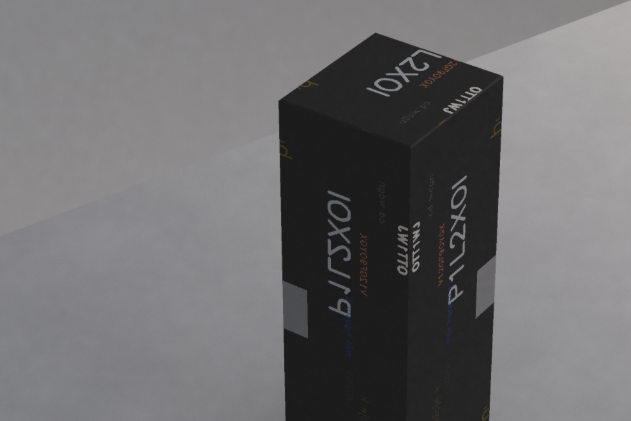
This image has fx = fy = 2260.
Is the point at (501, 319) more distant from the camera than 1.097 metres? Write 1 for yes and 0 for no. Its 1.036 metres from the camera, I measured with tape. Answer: 0
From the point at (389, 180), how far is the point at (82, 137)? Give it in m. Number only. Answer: 1.536
